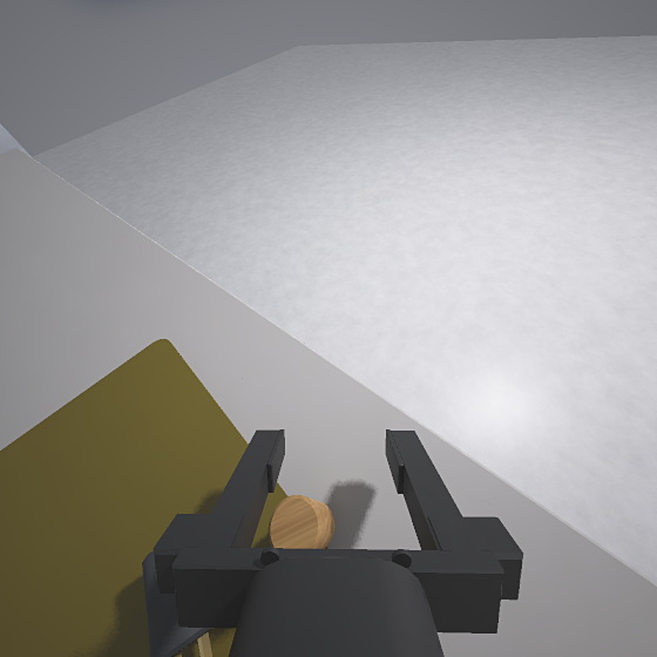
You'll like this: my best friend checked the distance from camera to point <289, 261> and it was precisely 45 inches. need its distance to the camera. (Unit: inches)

45

